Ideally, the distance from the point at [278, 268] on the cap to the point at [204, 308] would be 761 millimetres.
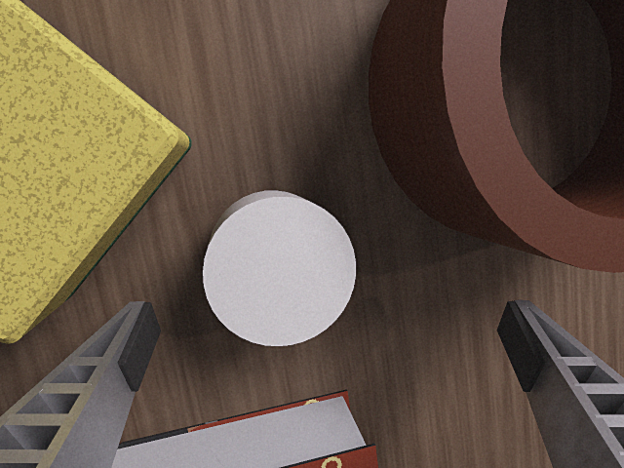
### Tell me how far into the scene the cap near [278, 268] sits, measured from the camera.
108 millimetres

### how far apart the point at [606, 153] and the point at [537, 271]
46 millimetres

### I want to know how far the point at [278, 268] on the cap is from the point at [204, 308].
39 millimetres

